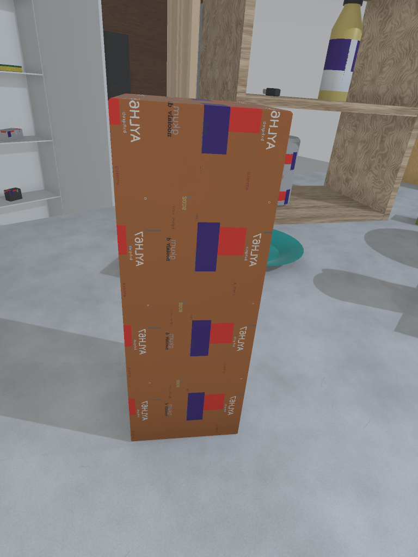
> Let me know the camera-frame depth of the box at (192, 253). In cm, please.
15.7
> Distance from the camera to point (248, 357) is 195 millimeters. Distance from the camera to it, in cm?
19.5
